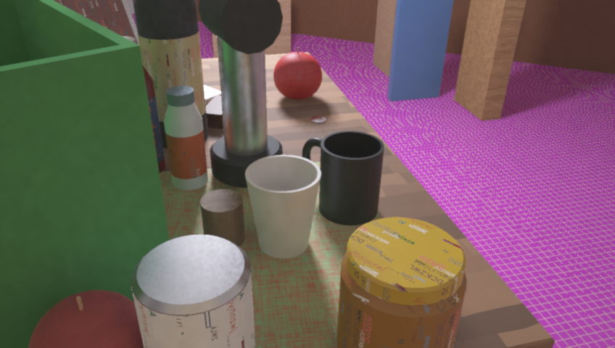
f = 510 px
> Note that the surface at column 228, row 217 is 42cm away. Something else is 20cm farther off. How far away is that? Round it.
62cm
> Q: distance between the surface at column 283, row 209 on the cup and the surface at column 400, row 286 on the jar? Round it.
14cm
